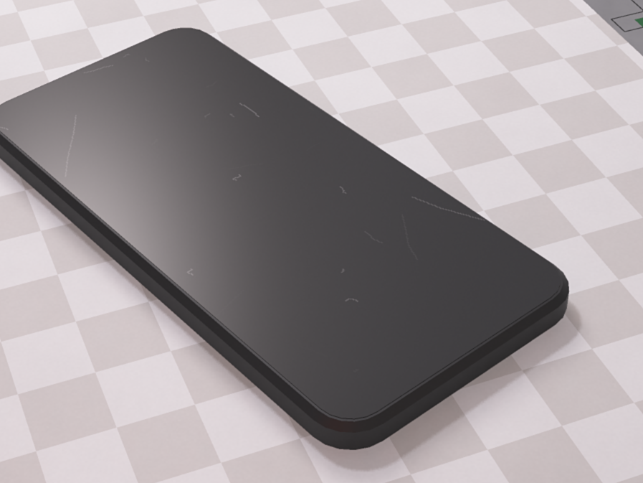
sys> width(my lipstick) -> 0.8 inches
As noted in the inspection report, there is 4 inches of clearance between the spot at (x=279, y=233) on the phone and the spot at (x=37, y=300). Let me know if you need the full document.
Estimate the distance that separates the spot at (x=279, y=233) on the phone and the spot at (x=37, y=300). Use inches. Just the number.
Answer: 4
